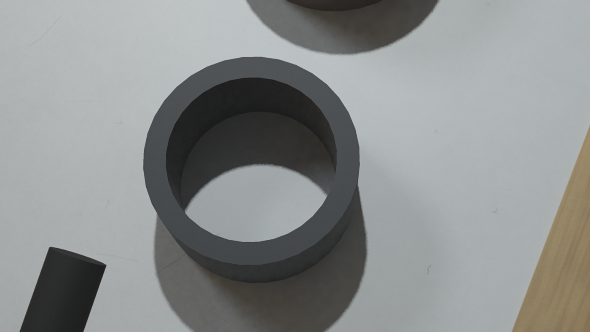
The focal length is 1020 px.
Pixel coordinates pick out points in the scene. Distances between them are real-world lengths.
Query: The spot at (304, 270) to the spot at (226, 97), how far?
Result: Roughly 9 cm in a straight line.
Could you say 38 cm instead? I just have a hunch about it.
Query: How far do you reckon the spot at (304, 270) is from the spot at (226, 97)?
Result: Roughly 9 cm.
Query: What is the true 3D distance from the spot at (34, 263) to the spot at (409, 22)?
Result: They're about 22.1 cm apart.
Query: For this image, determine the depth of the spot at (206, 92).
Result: Maybe 46.2 cm.
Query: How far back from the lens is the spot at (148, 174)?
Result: About 45 cm from the camera.
